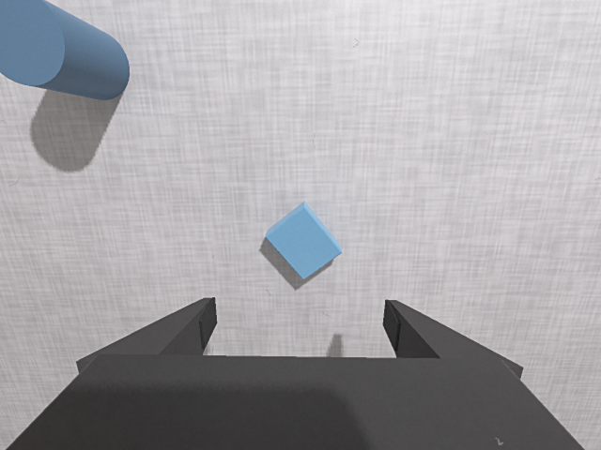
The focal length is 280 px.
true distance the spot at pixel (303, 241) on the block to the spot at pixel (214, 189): 6.9 cm
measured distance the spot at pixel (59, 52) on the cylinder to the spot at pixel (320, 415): 17.3 cm
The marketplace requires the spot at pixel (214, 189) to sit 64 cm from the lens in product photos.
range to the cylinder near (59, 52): 12.4 cm
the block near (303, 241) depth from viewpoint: 18.1 cm
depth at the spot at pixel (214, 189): 18.9 cm
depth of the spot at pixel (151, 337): 10.4 cm
